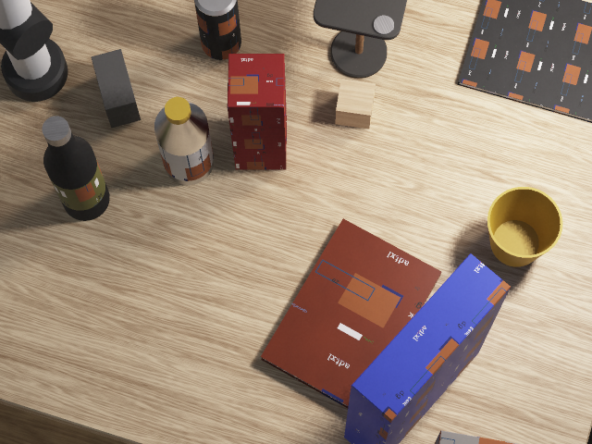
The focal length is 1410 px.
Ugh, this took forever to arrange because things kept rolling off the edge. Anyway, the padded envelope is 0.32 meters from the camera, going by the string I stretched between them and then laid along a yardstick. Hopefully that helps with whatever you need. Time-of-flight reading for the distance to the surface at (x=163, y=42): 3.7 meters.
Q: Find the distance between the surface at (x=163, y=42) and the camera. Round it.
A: 3.7 meters
